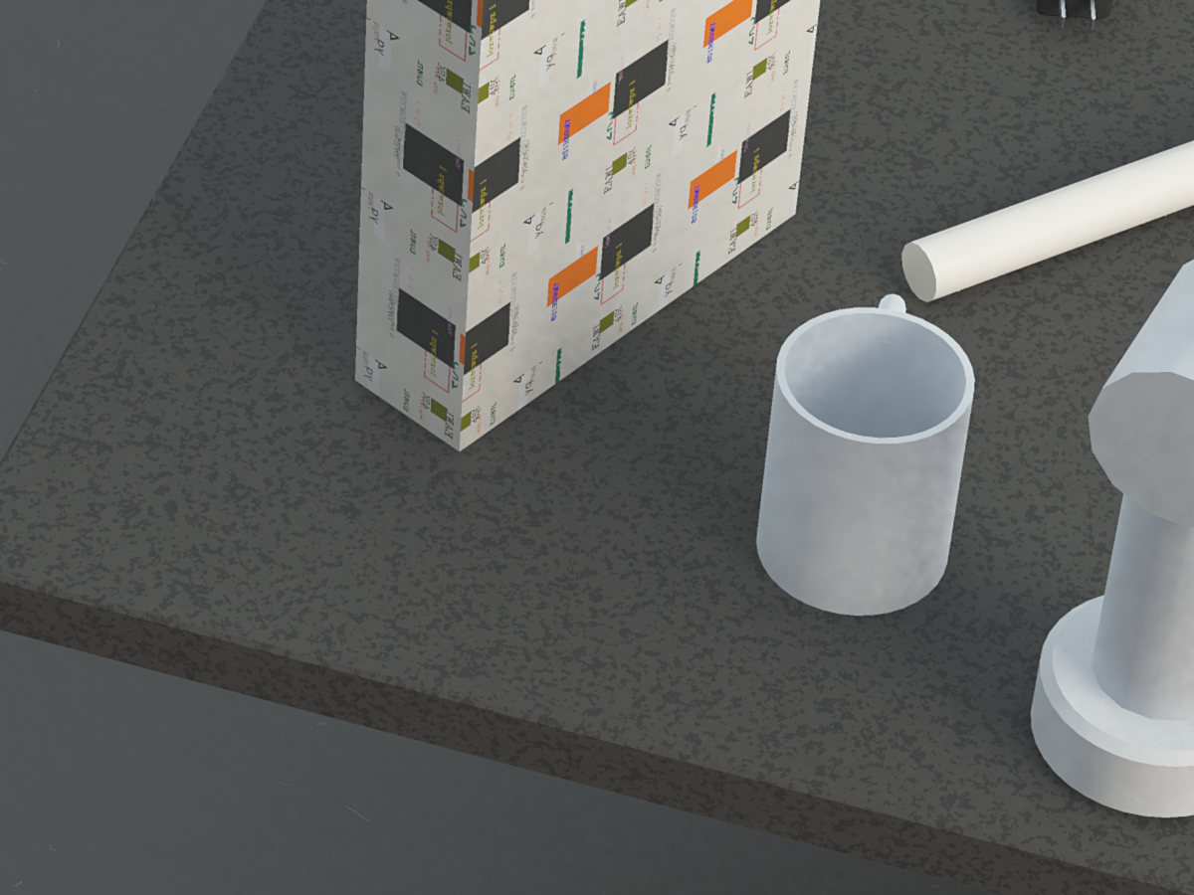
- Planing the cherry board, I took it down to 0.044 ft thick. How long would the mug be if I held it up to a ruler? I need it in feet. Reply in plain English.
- The longest visible dimension of the mug is 0.4 ft.
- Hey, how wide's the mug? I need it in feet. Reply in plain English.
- The width of the mug is 0.2 ft.
